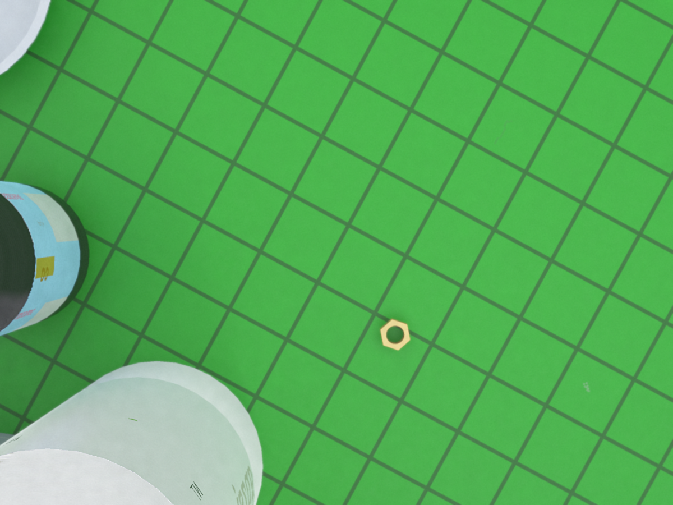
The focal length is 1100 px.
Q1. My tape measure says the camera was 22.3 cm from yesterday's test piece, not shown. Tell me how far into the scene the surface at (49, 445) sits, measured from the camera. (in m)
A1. 0.249

